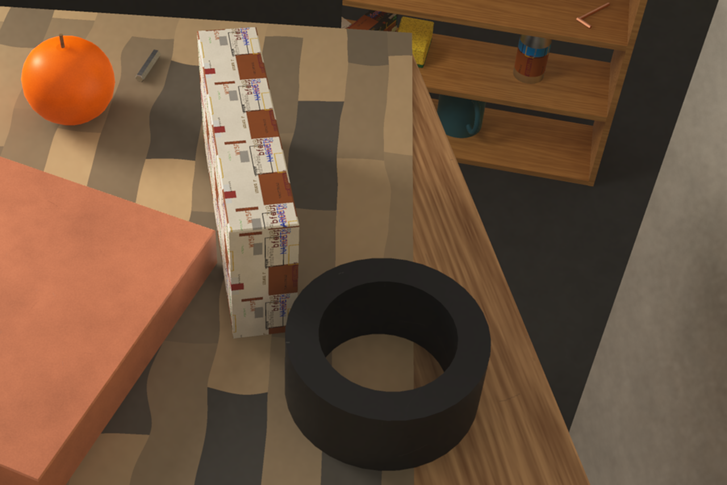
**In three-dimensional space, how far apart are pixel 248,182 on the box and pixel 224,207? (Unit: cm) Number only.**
2.2

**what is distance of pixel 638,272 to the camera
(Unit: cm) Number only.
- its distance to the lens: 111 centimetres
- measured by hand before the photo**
111

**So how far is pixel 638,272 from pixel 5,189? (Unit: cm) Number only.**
65.8

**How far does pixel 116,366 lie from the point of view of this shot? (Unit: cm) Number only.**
59.3

